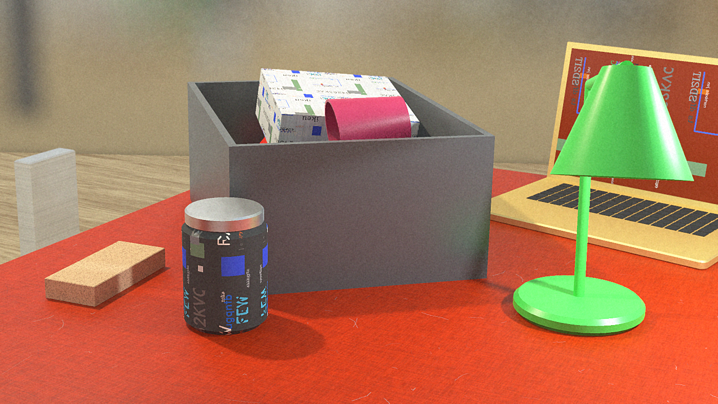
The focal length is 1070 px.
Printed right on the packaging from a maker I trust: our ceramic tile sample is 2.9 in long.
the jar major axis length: 5.5 in
